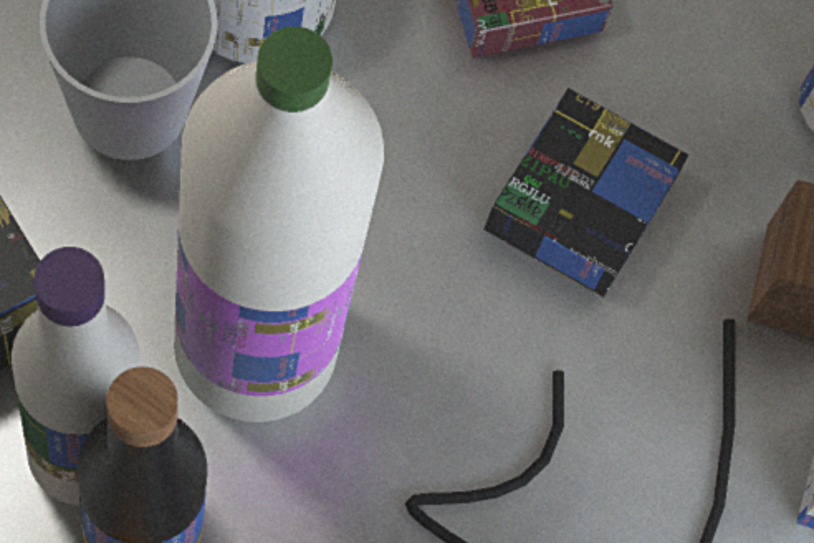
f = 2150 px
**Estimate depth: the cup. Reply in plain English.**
Approximately 118.8 centimeters.

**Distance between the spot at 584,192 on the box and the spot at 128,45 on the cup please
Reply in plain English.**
Approximately 26.3 centimeters.

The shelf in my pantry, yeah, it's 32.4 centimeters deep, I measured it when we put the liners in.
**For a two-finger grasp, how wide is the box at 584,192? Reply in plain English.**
Approximately 7.5 centimeters.

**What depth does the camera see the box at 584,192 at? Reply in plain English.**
115.1 centimeters from the camera.

